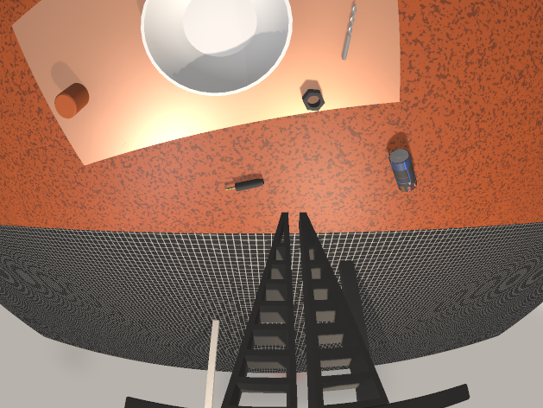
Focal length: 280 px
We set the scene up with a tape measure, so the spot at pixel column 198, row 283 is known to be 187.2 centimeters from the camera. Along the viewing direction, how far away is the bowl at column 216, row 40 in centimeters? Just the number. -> 23.3
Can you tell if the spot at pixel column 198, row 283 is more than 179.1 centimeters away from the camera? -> Yes.
